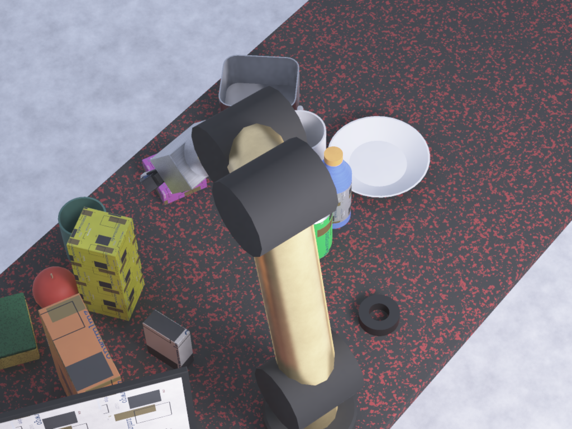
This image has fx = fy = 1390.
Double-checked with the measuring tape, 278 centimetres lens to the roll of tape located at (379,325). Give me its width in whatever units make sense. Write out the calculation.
Depth = 278.0 cm (from the question)
Endpoints: (358, 315), (399, 315)
Size in pixels = 399 - 358 = 41 px
Real size = depth * size in pixels / focal length = 278.0 * 41 / 1390 = 8.2 cm
